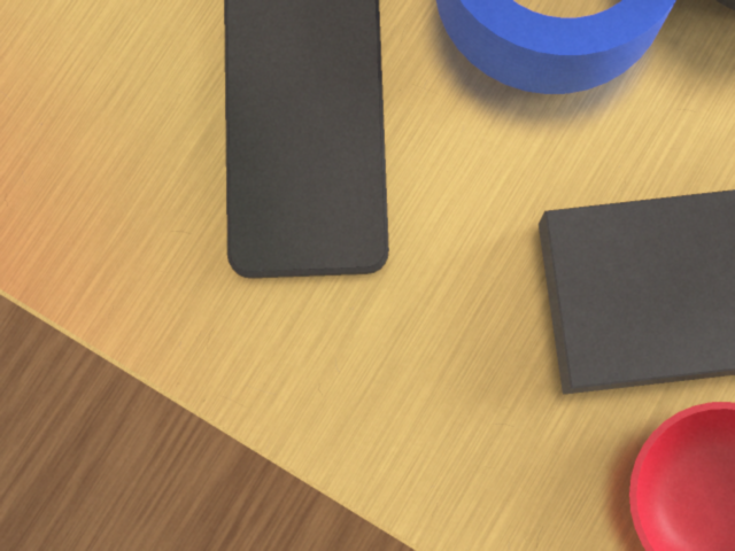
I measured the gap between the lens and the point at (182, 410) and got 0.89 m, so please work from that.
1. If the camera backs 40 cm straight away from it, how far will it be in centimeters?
129 cm
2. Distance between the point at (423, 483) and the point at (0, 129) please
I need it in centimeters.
Approx. 18.8 cm
